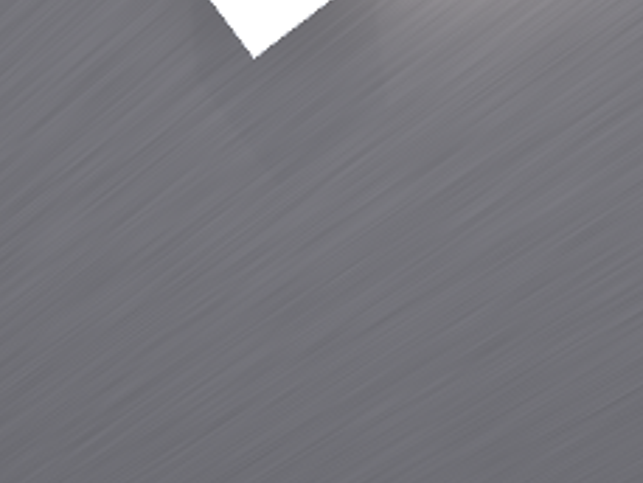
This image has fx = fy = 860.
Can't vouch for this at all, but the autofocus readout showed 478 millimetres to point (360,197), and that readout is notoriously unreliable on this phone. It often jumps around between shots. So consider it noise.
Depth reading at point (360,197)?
About 361 millimetres.
